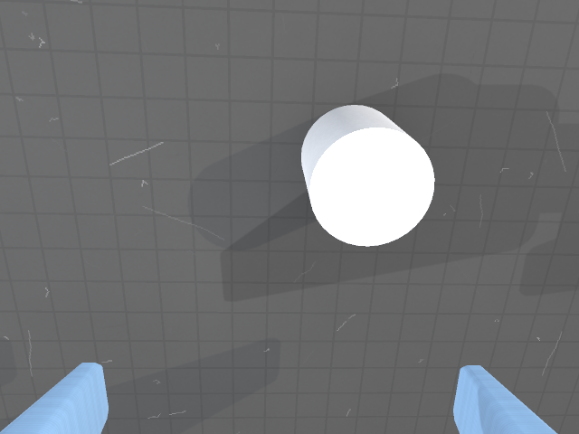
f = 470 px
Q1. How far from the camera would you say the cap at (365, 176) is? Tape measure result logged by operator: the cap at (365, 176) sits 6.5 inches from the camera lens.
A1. 6.5 inches

